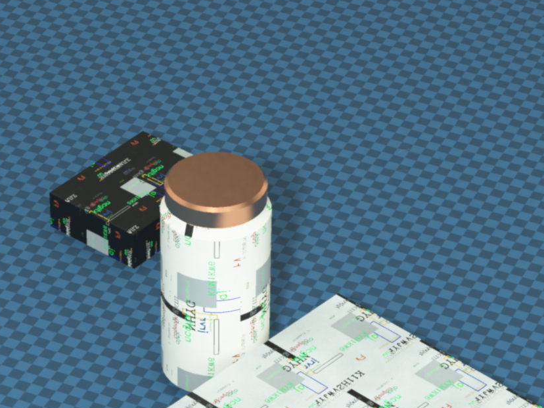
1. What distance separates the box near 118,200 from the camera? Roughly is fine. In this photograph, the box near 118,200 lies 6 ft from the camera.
6 ft.
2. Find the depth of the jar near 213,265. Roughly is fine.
~5 ft.
